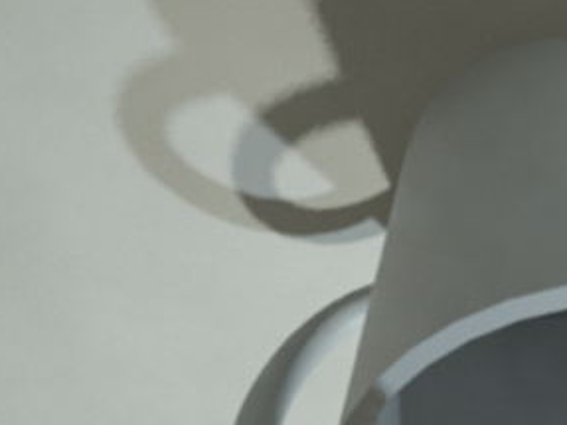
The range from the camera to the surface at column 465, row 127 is 5.5 inches.
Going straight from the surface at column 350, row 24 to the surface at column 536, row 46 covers 1.7 inches.
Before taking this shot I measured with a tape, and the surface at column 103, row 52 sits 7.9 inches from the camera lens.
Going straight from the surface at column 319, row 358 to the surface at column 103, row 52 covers 3.5 inches.
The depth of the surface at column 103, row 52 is 7.9 inches.
